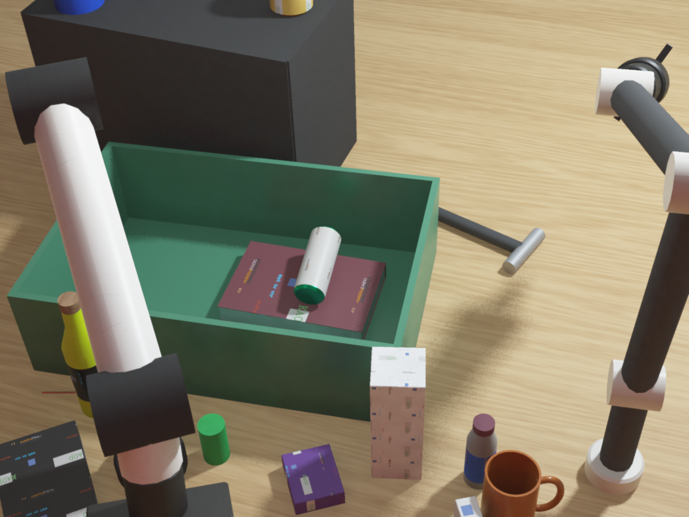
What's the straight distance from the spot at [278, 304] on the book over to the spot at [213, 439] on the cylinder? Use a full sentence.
Going straight from the spot at [278, 304] on the book to the spot at [213, 439] on the cylinder covers 30 cm.
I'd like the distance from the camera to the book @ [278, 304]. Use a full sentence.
The range from the camera to the book @ [278, 304] is 163 cm.
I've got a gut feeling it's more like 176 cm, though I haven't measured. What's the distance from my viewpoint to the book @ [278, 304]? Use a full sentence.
Seen from the camera, the book @ [278, 304] lies at a depth of 163 cm.
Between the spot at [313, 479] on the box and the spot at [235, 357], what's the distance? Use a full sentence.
A string stretched from the spot at [313, 479] on the box to the spot at [235, 357] would measure 22 cm.
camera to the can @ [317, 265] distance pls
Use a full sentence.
The depth of the can @ [317, 265] is 161 cm.
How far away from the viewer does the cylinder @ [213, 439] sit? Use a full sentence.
The range from the camera to the cylinder @ [213, 439] is 140 cm.
